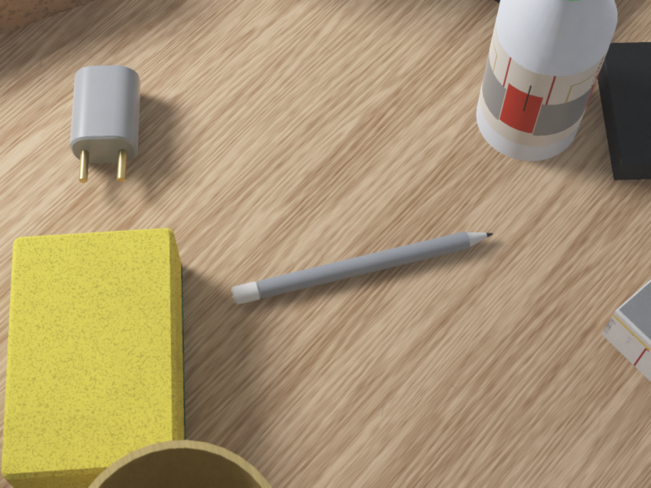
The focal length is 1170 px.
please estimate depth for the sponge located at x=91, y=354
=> Approx. 51.5 centimeters.
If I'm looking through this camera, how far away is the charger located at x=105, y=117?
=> Approx. 58.4 centimeters.
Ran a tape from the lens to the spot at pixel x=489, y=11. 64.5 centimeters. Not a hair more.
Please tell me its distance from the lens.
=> 64.5 centimeters.
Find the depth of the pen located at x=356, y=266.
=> Approx. 56.7 centimeters.
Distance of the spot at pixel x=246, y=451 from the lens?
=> Approx. 53.6 centimeters.
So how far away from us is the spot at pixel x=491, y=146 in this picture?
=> Approx. 60.7 centimeters.
